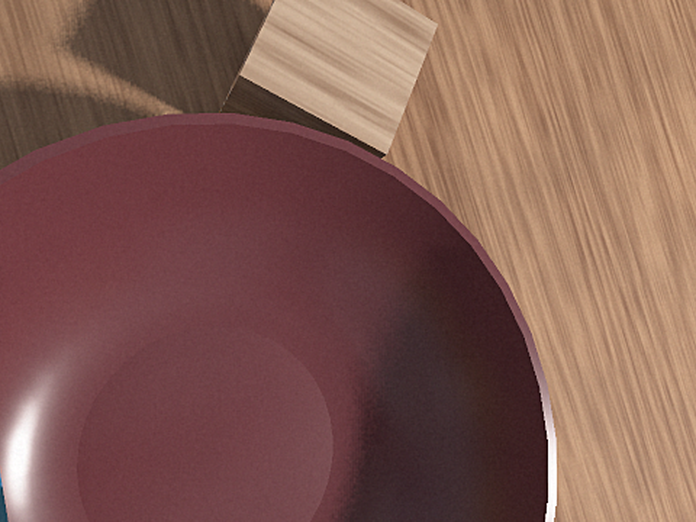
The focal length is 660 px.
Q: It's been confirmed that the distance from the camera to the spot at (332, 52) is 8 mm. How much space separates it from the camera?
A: That 8 mm doesn't fit this picture. I'd estimate 194 mm.
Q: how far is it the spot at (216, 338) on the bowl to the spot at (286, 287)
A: approx. 28 mm
